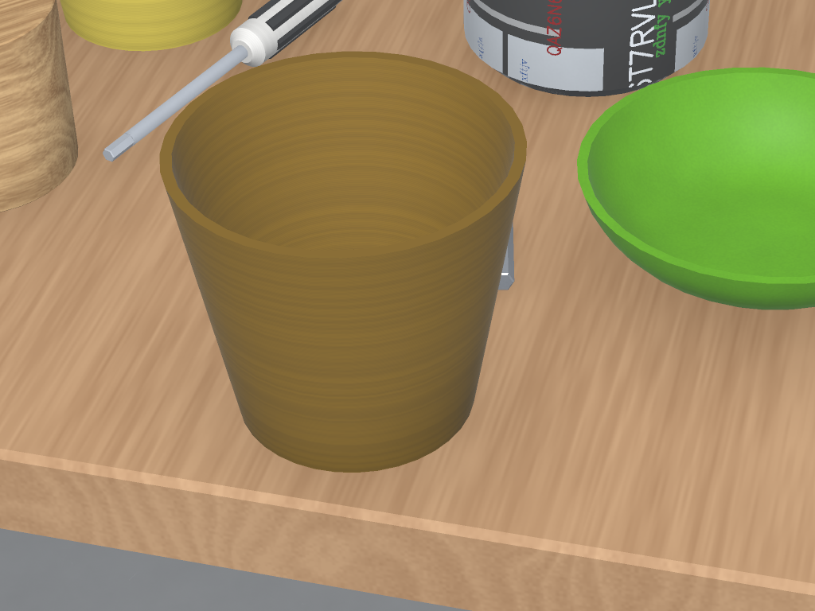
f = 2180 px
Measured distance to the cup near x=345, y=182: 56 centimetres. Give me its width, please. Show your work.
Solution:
Distance from the camera ≈ 56.0 cm (from the question)
Opposite edges: (205, 307), (517, 202)
Size in the image = sqrt((517 - 205)^2 + (307 - 202)^2) = 329 px
Physical size = distance from the camera * size in the image / focal length = 56.0 * 329 / 2180 = 8.5 cm
